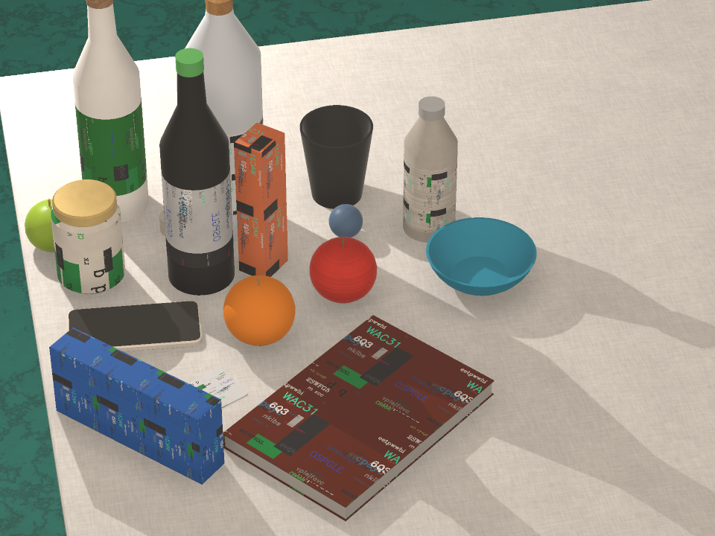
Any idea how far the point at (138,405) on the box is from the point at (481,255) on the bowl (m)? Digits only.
0.49
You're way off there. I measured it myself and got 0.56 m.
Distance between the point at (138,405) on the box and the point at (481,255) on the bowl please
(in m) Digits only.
0.56
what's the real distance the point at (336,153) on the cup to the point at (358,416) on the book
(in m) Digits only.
0.43
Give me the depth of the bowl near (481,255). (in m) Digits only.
3.05
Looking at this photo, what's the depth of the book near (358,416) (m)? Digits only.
2.79
